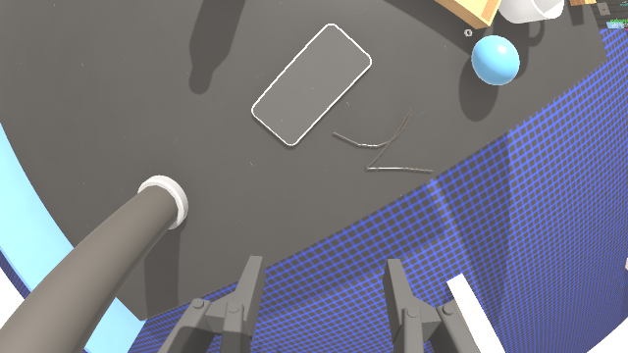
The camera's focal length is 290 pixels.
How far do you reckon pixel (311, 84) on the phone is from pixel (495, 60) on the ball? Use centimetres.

23.3 centimetres

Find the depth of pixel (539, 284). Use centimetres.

153.2 centimetres

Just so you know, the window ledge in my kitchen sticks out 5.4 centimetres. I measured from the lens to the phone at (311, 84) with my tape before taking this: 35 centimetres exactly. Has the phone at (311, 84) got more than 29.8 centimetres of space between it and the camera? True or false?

true

